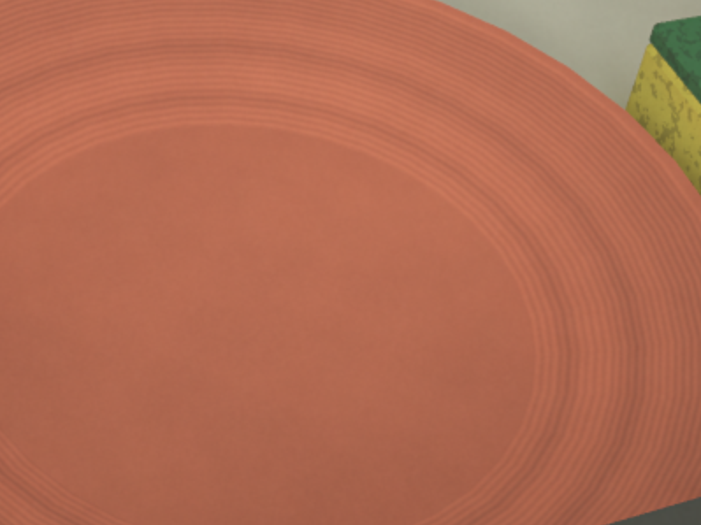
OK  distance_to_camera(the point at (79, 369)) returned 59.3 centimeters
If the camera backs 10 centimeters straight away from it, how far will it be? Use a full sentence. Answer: Going by the figure you gave, it's 69.3 centimeters.
